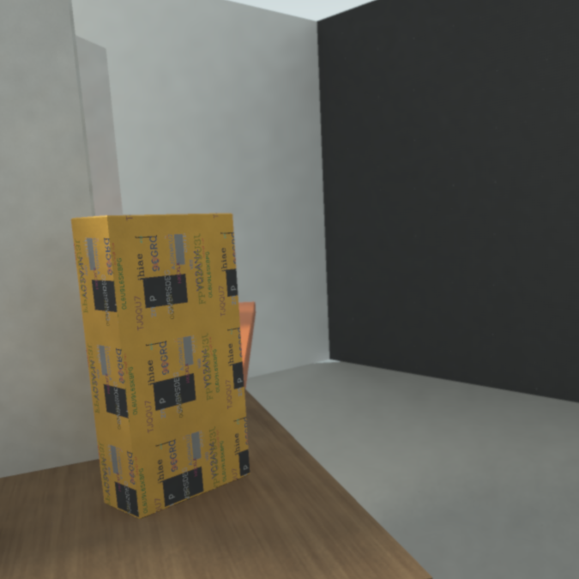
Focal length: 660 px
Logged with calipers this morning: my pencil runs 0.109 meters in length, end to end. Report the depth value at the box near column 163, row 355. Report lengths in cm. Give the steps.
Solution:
True size ≈ 17.6 cm
Edge pixels: (151, 214), (171, 505)
Size in pixels = √((171 − 151)² + (505 − 214)²) = 292 px
Depth = focal length × true size / size in pixels = 660 × 17.6 / 292 = 39.8 cm
